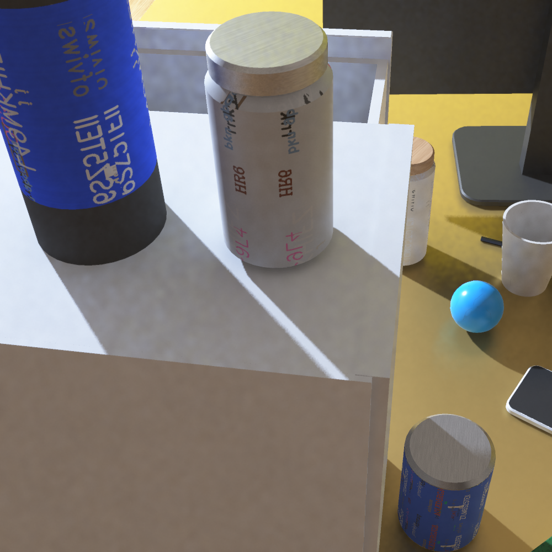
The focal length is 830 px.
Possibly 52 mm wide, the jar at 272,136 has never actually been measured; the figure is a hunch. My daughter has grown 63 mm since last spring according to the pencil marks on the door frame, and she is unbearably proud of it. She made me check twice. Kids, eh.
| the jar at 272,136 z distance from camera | 381 mm |
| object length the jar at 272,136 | 128 mm |
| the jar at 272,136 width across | 59 mm |
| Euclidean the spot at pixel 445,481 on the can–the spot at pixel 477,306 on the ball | 265 mm |
